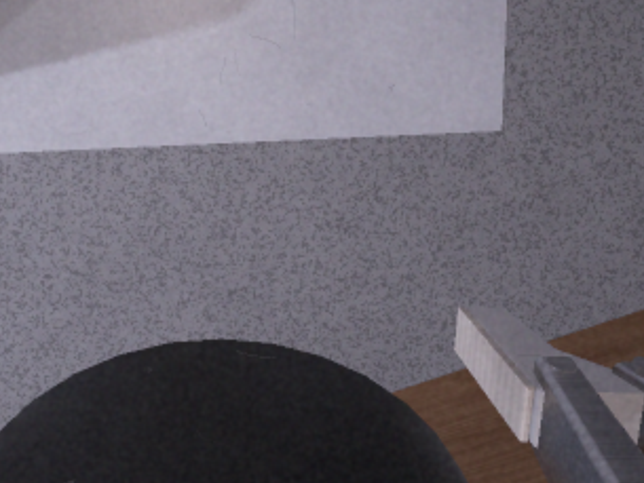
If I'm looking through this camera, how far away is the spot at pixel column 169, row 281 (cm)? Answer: about 36.7 cm
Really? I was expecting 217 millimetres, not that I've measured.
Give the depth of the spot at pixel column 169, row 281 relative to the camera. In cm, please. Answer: about 36.7 cm
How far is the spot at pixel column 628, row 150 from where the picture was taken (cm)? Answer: about 37.8 cm
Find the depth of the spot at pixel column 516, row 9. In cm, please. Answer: about 33.7 cm
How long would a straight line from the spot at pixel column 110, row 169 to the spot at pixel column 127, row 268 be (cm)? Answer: about 6.4 cm
